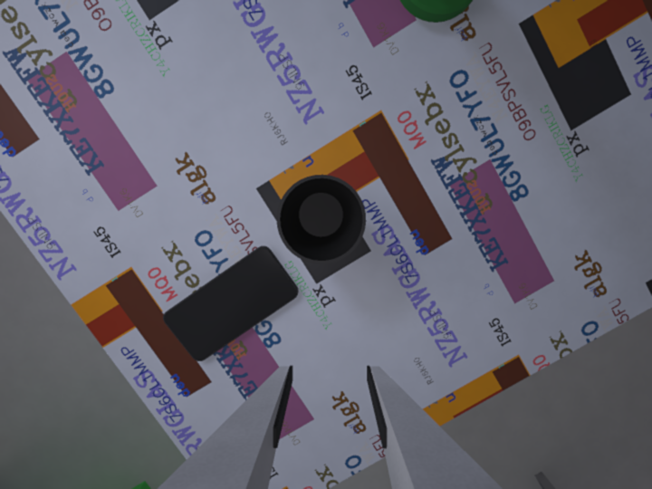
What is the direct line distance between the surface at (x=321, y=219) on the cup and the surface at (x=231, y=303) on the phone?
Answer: 5.5 inches.
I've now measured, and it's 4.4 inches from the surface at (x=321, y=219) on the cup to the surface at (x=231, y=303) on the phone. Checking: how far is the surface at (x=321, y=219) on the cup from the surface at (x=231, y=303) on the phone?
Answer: 4.4 inches.
